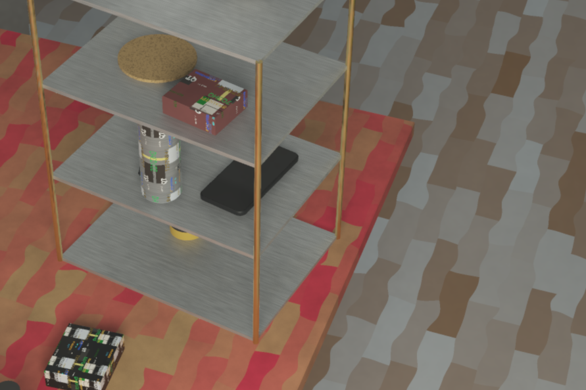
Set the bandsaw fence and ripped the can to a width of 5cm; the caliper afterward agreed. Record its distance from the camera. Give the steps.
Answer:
True span = 5.0 cm (given)
Endpoints: (140, 164), (180, 161)
Span in pixels = √((180 − 140)² + (164 − 161)²) = 40 px
Focal length ≈ 1410 px
Depth = focal length × true span ÷ span in pixels = 1410 × 5.0 ÷ 40 = 176.2 cm
